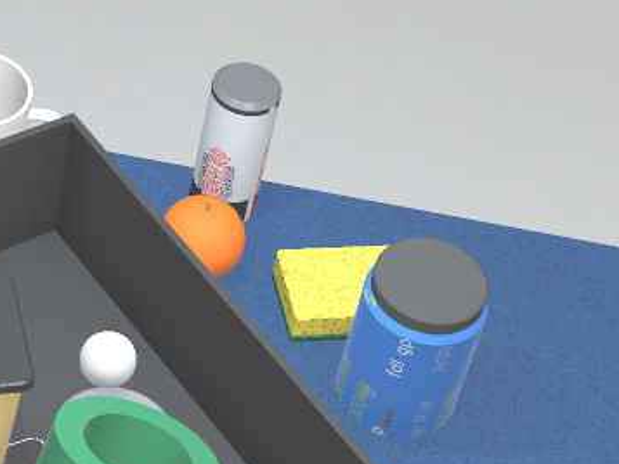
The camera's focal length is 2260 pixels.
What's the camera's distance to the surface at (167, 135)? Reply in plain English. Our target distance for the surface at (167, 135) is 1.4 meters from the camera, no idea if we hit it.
Approximately 2.9 meters.
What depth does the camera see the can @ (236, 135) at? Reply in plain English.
It's roughly 1.7 meters from the lens.
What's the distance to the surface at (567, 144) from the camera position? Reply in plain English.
Close to 3.1 meters.
